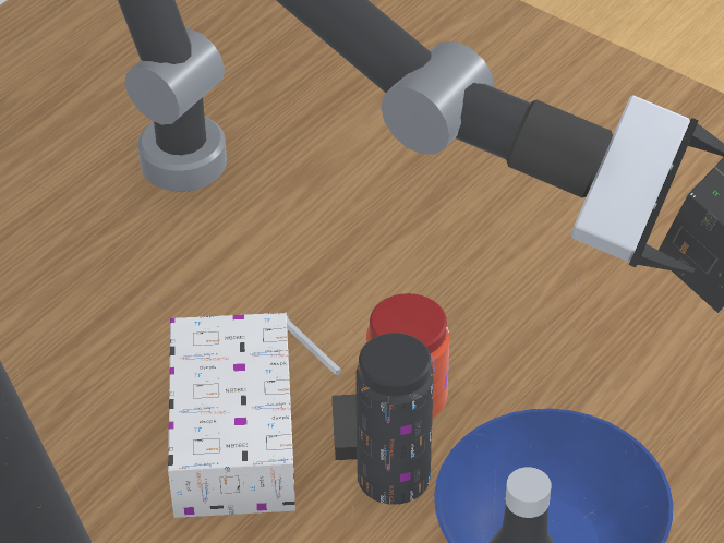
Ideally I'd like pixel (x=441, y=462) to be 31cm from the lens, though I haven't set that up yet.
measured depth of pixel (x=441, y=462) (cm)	157
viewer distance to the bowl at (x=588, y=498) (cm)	153
